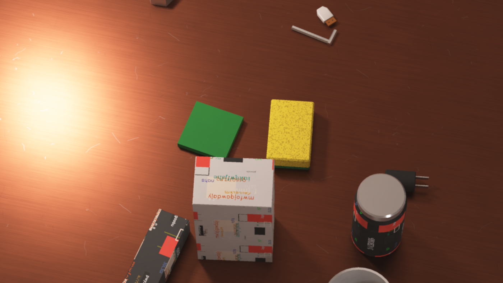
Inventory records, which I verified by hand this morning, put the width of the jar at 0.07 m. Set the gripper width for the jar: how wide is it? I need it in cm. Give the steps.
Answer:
Physical span = 7.0 cm, as given
There's nothing to calculate: the width is 7.0 cm.
